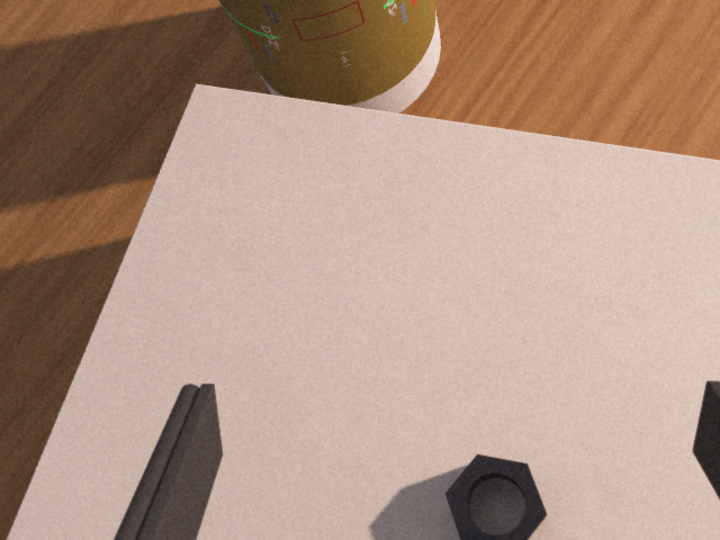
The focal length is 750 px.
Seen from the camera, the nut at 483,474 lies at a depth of 14 centimeters.
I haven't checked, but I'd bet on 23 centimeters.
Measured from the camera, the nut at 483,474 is 14 centimeters away.
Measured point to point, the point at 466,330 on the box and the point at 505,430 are 2 centimeters apart.
